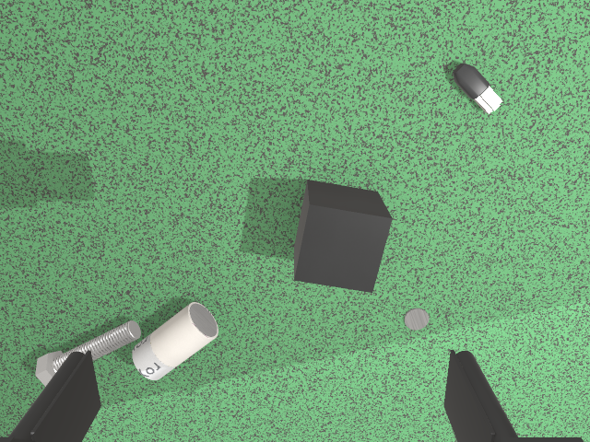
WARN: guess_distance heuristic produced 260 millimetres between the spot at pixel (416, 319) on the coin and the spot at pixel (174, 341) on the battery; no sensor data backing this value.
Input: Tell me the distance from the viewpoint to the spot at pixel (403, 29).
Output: 309 millimetres or so.
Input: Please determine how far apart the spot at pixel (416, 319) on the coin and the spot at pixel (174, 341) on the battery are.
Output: Just about 189 millimetres.
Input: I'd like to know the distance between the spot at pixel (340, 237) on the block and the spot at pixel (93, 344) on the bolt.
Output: About 219 millimetres, straight-line.
